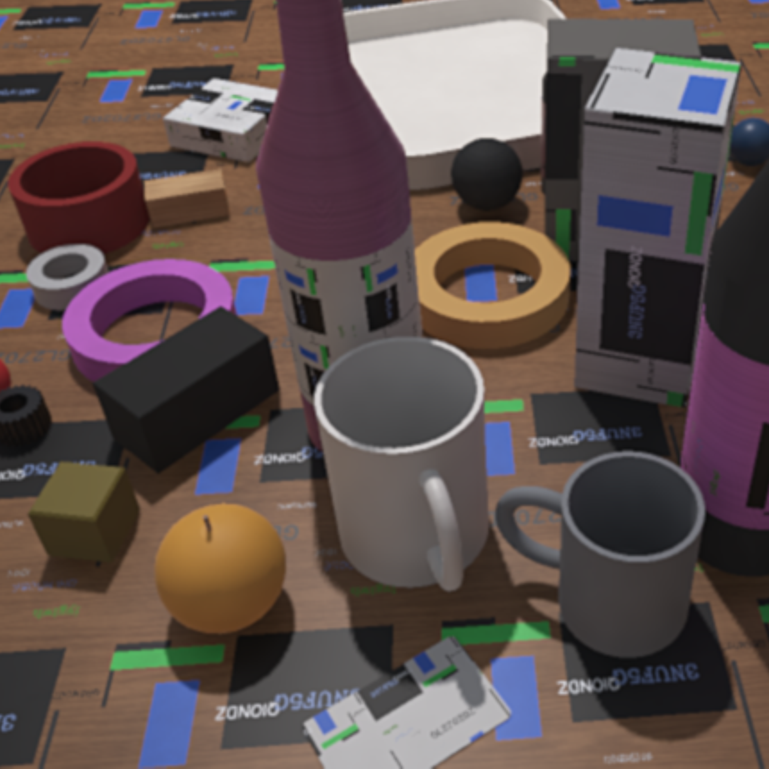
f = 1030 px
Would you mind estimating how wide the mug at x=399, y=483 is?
79 millimetres.
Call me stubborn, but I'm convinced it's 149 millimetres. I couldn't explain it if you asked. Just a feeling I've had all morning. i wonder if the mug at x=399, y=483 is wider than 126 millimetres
No.
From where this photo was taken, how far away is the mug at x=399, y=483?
497 millimetres.
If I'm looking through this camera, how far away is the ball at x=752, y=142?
843 millimetres.
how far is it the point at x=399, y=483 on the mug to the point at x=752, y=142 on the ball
484 millimetres.
